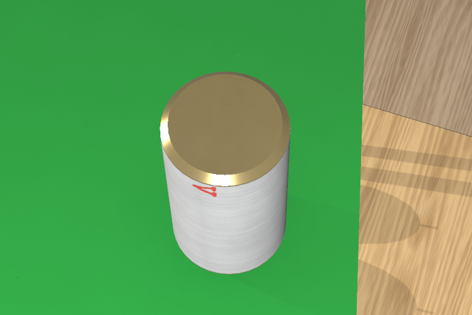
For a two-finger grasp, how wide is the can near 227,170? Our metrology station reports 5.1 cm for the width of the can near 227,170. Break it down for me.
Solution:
True size ~ 5.1 cm (from the question)
Answer: 5.1 cm
